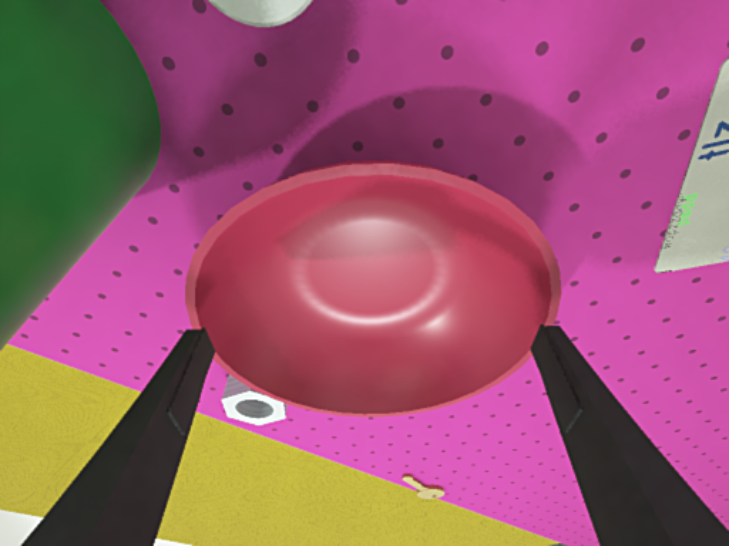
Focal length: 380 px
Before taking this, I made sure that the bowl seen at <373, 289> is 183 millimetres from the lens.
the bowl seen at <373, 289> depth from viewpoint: 183 millimetres
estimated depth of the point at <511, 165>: 145 millimetres
